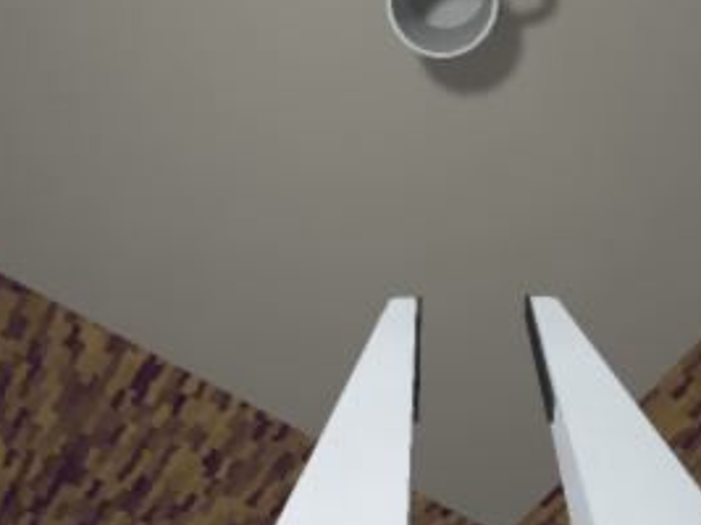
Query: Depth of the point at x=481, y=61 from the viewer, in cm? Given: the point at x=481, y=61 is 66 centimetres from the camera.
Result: 66
